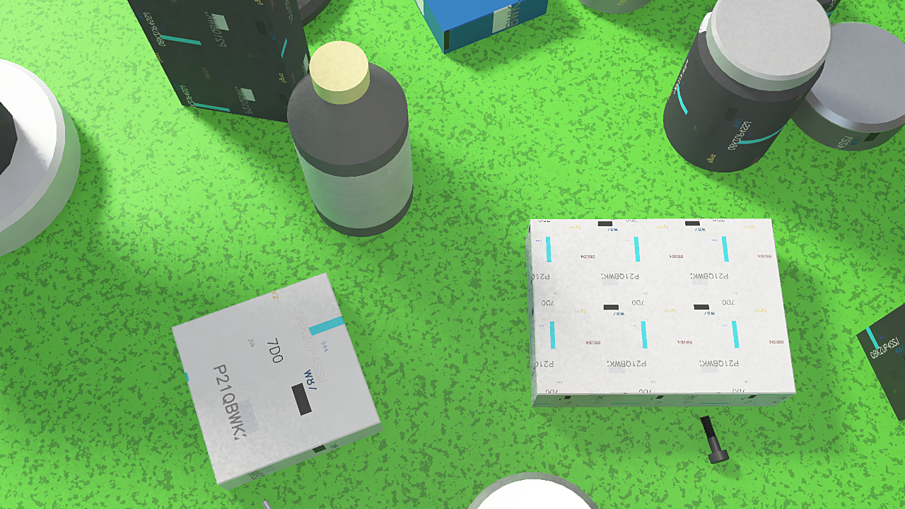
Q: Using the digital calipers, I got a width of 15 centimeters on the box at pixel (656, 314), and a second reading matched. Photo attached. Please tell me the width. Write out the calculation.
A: Actual span ≈ 15.0 cm (your figure)
No estimate is needed, so the answer is 15.0 cm.
